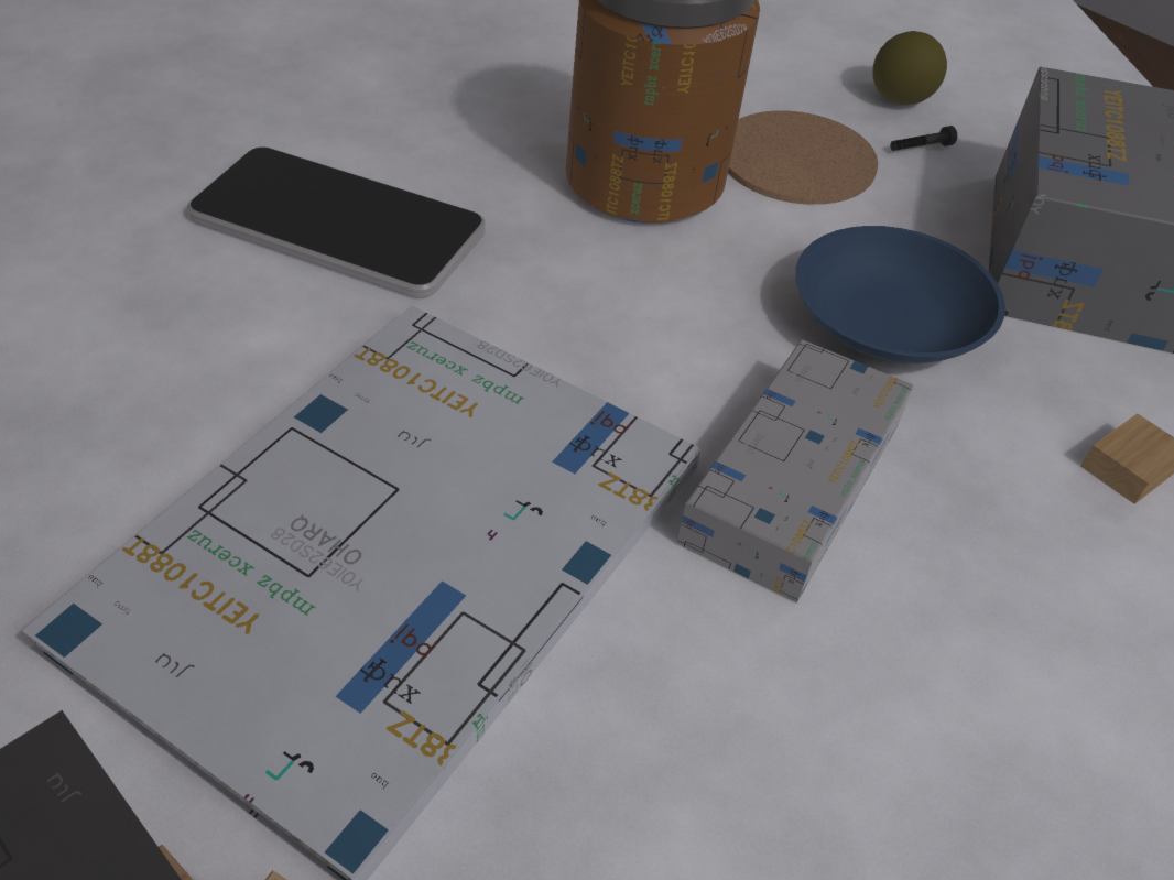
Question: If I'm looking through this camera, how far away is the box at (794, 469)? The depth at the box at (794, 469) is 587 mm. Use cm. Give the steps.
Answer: Distance = 58.7 cm, as given
No estimate is needed, so the answer is 58.7 cm.
